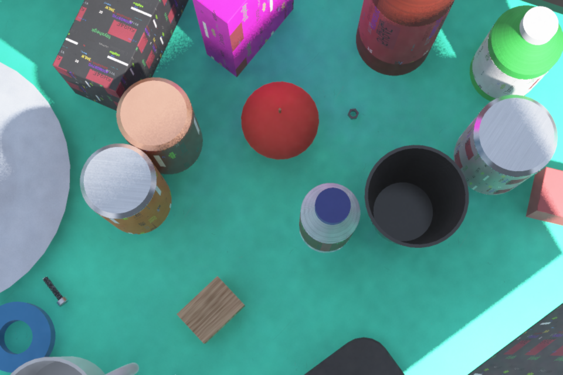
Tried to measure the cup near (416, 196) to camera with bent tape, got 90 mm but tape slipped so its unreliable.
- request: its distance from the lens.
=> Maybe 947 mm.
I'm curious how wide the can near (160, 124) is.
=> Maybe 61 mm.
